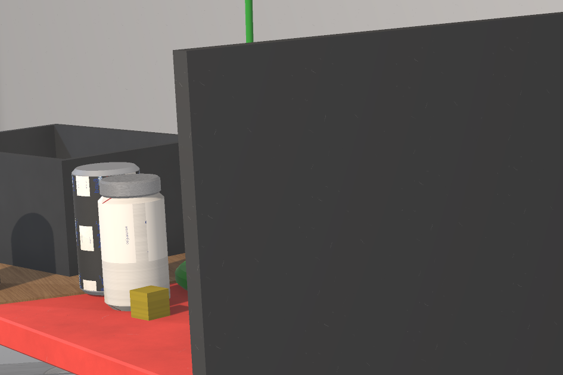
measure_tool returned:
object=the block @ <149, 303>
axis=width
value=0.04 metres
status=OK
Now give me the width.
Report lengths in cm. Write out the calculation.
Actual size = 4.0 cm (from the question)
Answer: 4.0 cm
